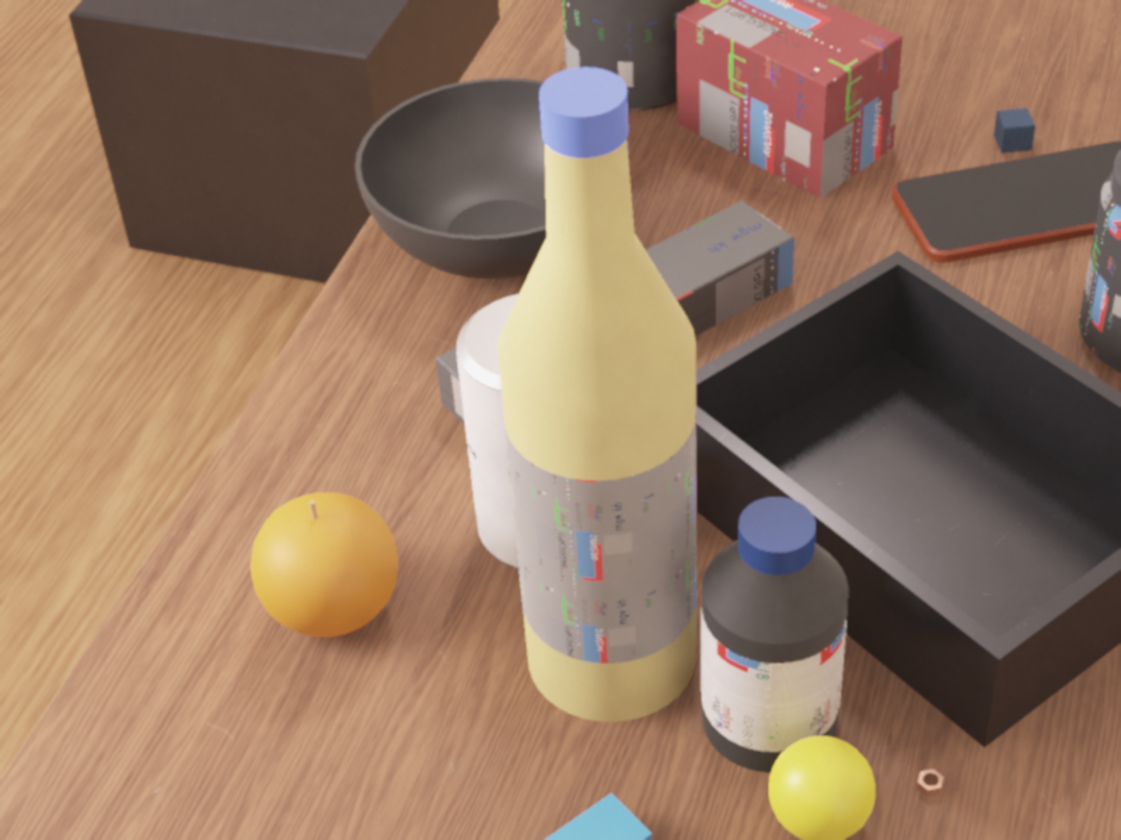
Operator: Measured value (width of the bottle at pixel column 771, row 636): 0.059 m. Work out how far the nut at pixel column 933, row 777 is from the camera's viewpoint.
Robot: 0.831 m
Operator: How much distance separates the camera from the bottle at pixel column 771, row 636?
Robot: 0.779 m
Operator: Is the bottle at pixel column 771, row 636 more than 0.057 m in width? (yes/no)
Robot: Yes
